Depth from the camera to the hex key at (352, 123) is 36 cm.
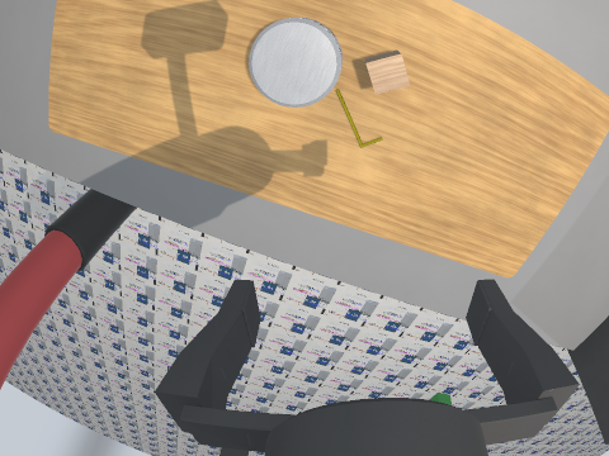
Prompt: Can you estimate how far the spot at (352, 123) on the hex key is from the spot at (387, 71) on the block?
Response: 7.7 cm

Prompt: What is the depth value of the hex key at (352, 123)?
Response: 36 cm

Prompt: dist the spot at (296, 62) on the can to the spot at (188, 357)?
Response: 27.1 cm

